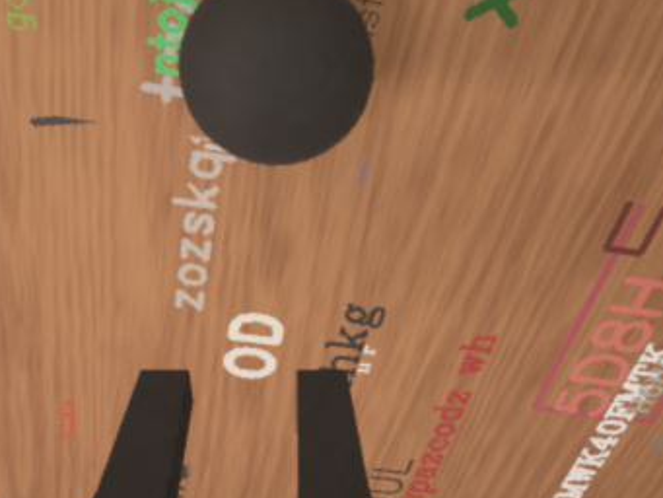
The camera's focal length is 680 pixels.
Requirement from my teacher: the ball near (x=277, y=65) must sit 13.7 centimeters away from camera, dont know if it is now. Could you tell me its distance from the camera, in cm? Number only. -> 16.7
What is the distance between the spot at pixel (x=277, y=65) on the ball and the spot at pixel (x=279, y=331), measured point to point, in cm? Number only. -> 15
